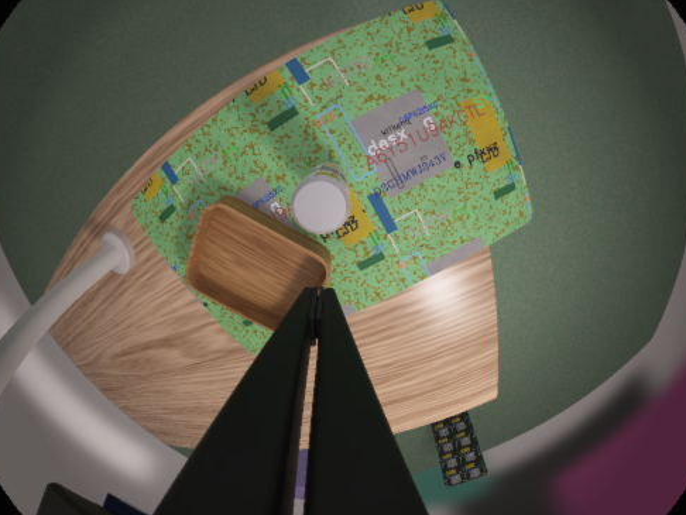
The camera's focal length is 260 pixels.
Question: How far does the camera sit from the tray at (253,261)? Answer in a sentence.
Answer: The tray at (253,261) sits about 15.2 in away.

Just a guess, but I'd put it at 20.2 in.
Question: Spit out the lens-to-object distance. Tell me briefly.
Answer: Roughly 15.2 in from the viewpoint.

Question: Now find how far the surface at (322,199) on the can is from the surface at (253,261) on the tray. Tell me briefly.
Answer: Around 8.6 in.

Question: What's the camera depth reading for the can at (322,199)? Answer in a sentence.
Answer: I'd say 8.4 in.

